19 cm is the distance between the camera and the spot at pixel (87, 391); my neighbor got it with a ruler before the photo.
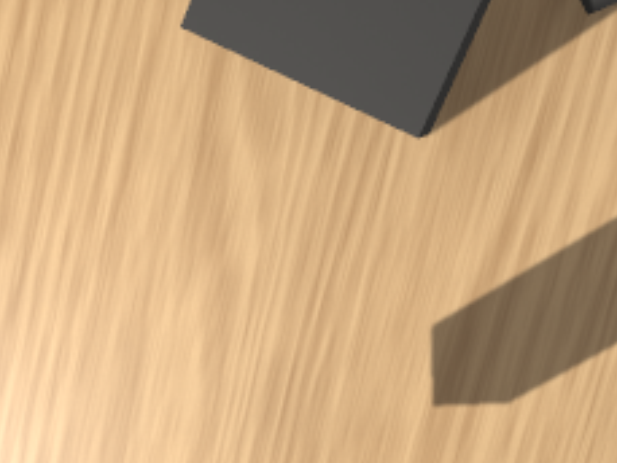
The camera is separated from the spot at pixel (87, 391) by 19 cm.
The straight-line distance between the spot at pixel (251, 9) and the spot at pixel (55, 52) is 6 cm.
